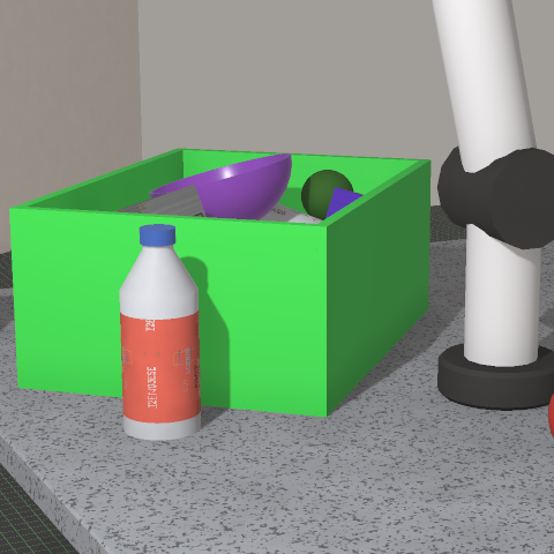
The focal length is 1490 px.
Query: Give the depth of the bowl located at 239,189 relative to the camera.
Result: around 1.46 metres
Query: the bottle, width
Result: around 0.06 metres
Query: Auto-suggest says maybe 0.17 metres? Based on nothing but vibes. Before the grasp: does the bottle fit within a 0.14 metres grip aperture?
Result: yep
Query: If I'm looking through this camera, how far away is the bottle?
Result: around 1.23 metres
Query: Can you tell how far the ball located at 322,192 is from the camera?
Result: around 1.57 metres
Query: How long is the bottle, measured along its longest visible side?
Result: around 0.18 metres
